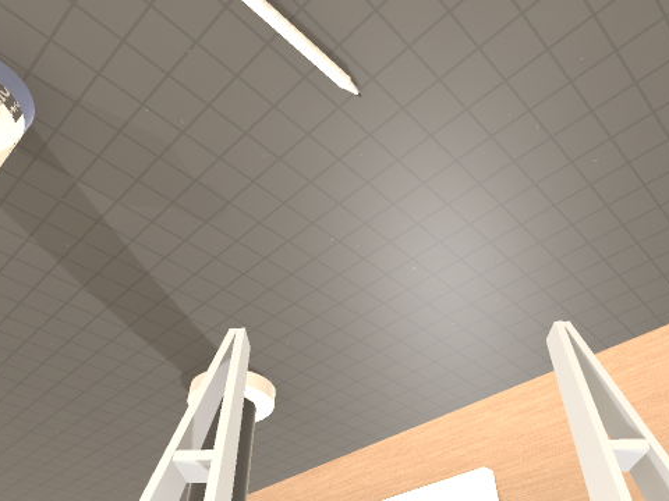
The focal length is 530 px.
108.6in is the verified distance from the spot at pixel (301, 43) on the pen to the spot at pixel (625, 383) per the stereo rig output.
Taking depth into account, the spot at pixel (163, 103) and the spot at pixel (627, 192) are 15.2in apart.
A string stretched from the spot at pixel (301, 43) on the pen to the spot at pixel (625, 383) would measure 108.6in.
